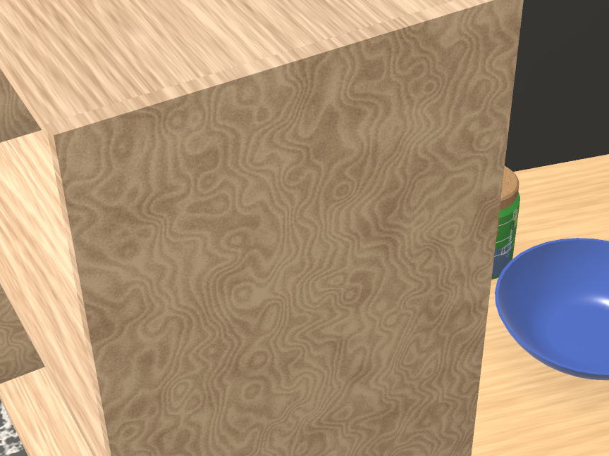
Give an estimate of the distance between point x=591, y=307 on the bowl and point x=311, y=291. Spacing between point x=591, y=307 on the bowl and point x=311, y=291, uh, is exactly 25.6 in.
25.6 in

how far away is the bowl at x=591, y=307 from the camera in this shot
Approximately 52.5 in

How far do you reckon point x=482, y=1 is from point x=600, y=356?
Approximately 26.4 in

